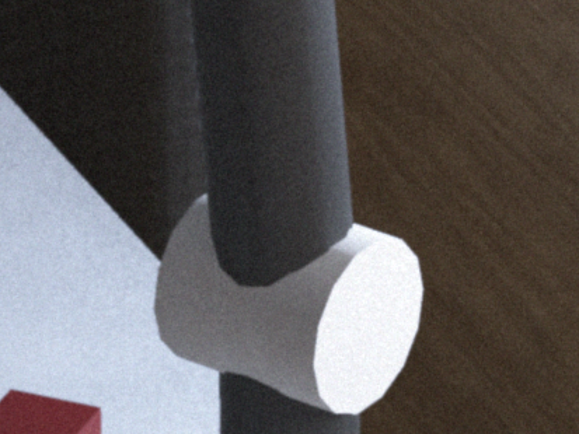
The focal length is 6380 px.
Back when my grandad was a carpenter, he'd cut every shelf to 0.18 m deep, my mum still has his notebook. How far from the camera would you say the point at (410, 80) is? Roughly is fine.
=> around 3.5 m
